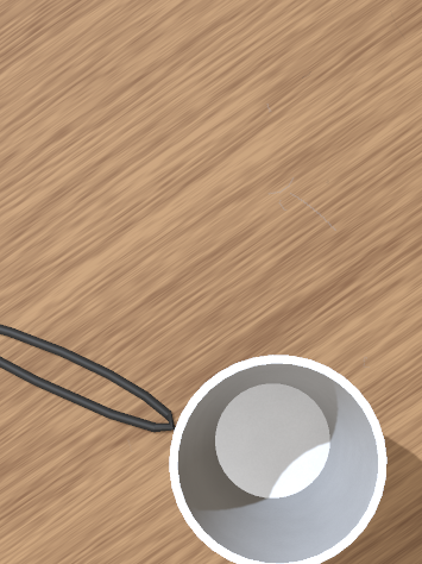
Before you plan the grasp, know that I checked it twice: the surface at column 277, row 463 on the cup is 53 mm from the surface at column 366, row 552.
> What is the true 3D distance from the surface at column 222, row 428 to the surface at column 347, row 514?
Straight line: 91 mm.
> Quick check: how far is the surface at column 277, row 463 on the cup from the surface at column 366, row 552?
It's 53 mm.
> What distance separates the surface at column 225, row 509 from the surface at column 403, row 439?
92 mm
